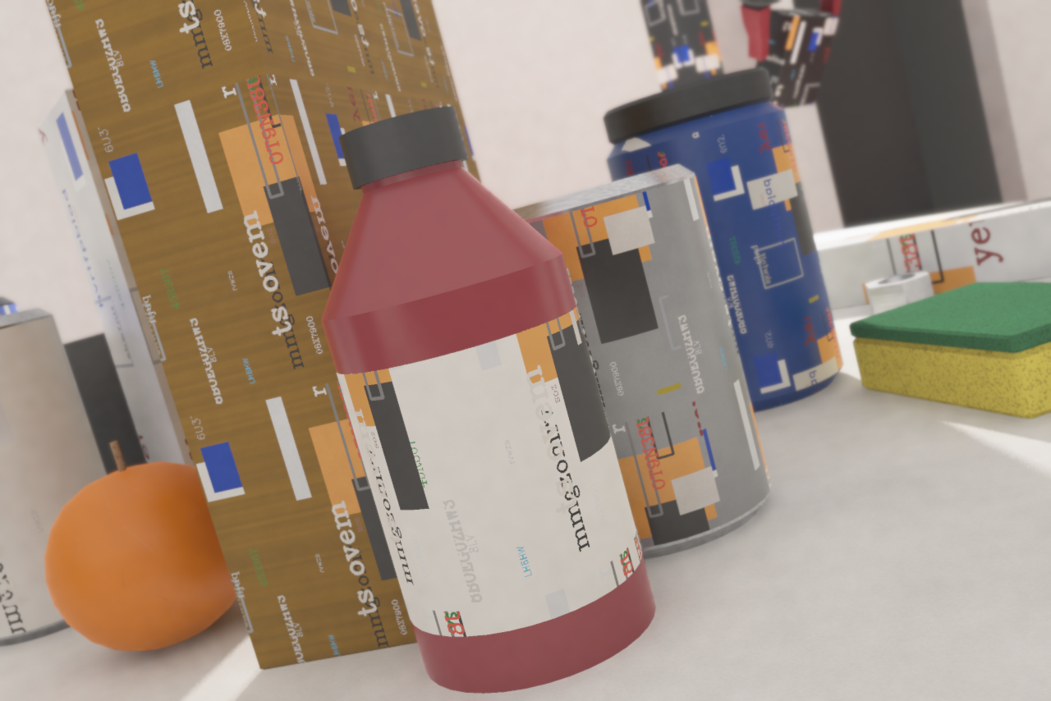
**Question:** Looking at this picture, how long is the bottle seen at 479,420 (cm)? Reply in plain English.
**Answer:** The longest visible dimension of the bottle seen at 479,420 is 13.9 centimeters.

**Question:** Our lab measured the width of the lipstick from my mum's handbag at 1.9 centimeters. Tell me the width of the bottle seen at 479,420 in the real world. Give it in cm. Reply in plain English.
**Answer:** Edge to edge, the bottle seen at 479,420 spans 6.1 centimeters.

